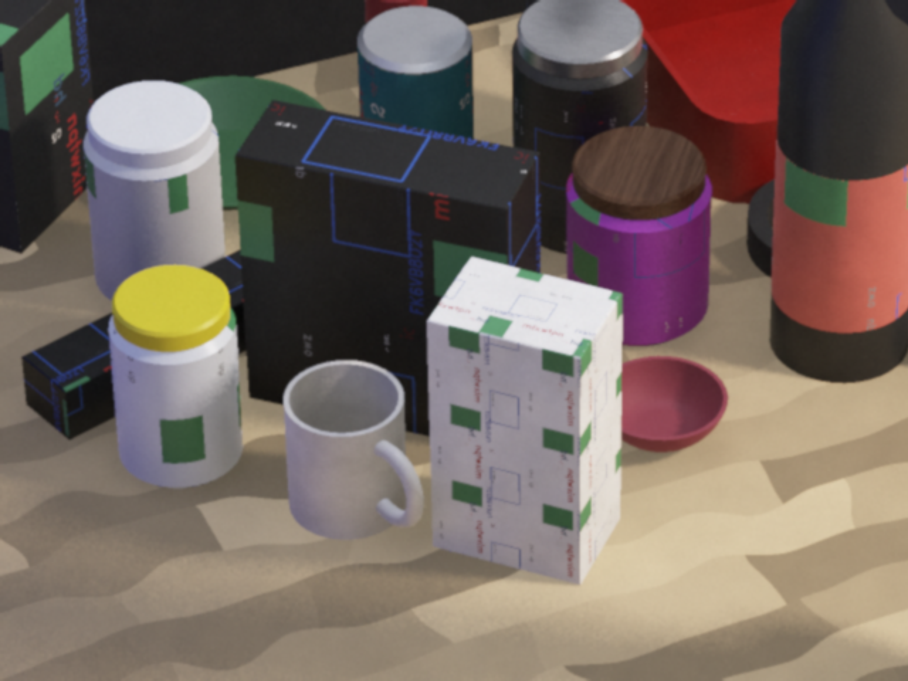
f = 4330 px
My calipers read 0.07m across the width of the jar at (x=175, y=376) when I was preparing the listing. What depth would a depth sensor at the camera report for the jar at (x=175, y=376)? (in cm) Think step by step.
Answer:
Actual size ≈ 7.0 cm (as stated)
Opposite edges: (113, 380), (238, 372)
Apparent size = sqrt((238 - 113)^2 + (380 - 372)^2) = 125 px
Distance = focal length * actual size / apparent size = 4330 * 7.0 / 125 = 242.5 cm
